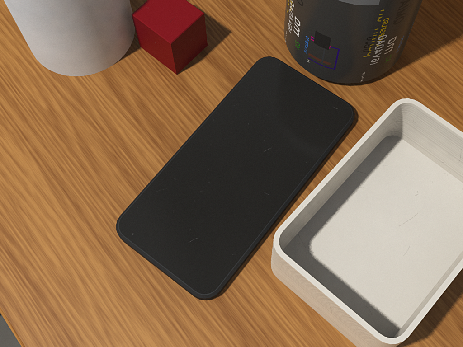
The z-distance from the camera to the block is 14.9 in.
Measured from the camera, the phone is 14.5 in away.
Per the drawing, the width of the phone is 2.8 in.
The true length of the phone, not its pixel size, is 5.8 in.
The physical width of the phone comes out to 2.8 in.
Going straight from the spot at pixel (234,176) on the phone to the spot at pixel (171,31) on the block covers 3.7 in.
